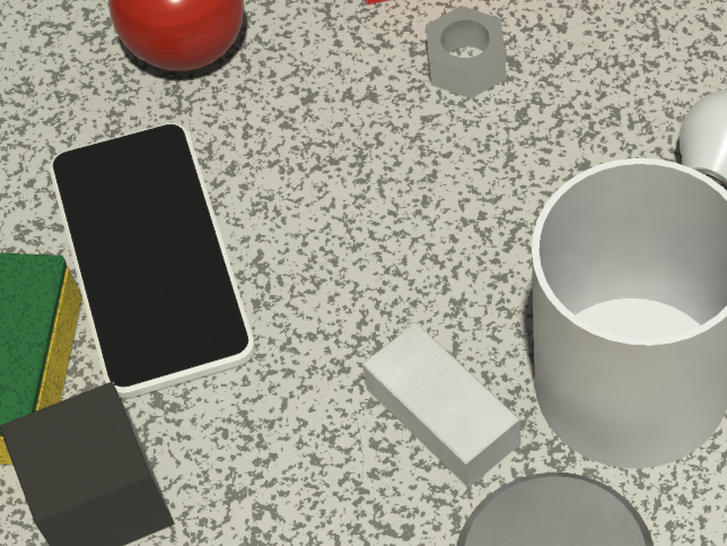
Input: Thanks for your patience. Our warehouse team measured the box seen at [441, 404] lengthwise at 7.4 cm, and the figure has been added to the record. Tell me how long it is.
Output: 7.4 cm
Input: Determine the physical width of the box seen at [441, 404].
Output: around 3.7 cm
